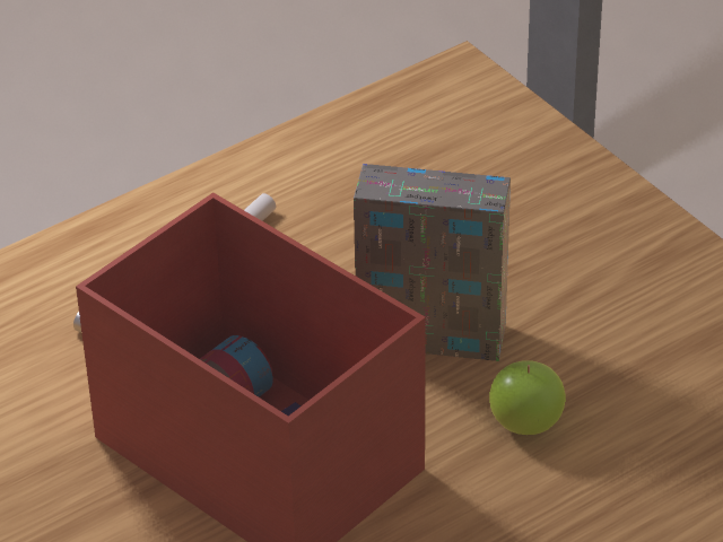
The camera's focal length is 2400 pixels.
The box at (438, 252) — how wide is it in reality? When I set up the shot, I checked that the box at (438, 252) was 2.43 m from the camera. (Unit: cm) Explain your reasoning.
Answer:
Depth = 243.0 cm, as given
Opposite edges: (354, 259), (507, 265)
Apparent size = √((507 - 354)² + (265 - 259)²) = 153 px
Physical size = depth · apparent size / focal length = 243.0 · 153 / 2400 = 15.5 cm
